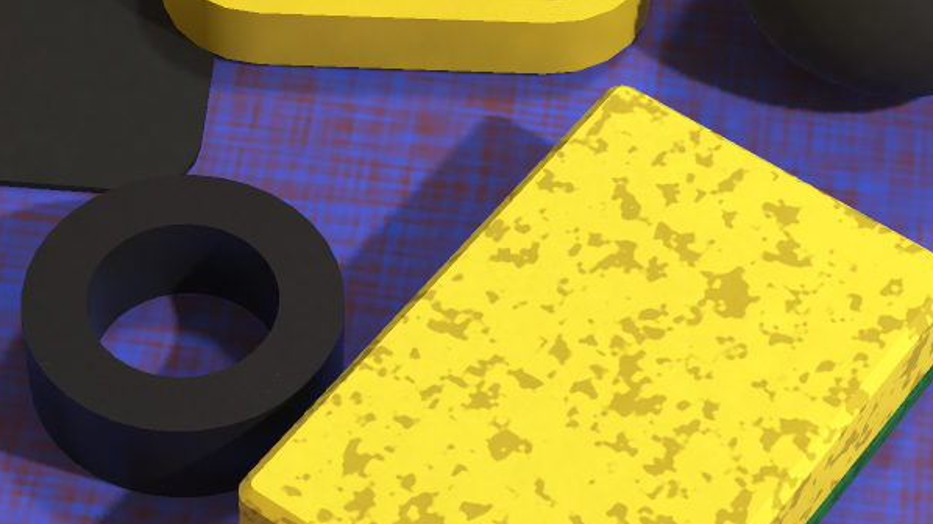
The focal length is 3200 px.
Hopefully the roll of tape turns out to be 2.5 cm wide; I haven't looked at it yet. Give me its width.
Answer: About 5.2 cm.
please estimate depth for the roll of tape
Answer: About 54.5 cm.
